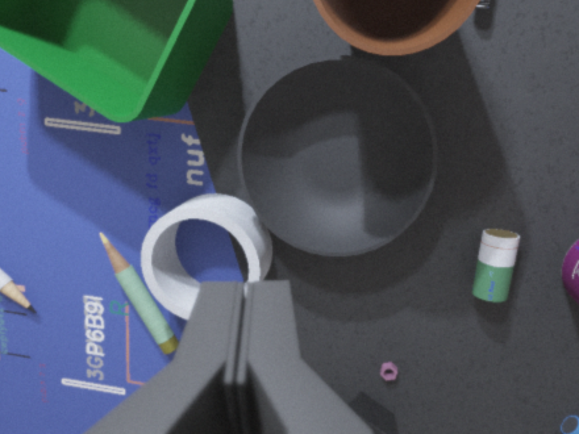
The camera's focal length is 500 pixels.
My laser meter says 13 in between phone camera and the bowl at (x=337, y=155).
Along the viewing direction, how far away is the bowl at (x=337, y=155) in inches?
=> 13 in
